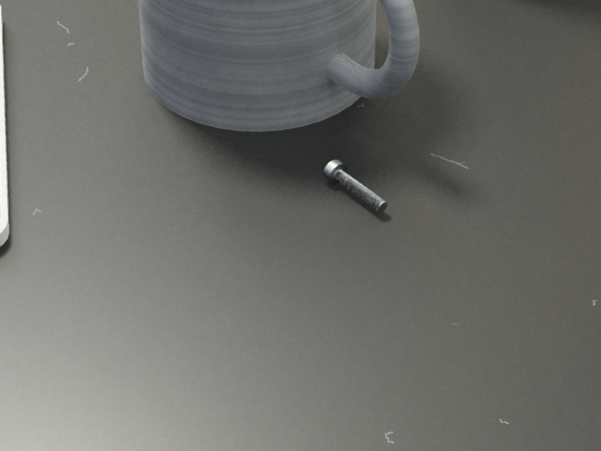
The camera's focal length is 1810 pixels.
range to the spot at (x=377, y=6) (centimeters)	69.2
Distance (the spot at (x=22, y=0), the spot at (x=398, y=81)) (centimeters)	17.6
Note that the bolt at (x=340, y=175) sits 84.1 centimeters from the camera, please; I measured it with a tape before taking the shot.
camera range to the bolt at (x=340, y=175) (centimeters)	84.1
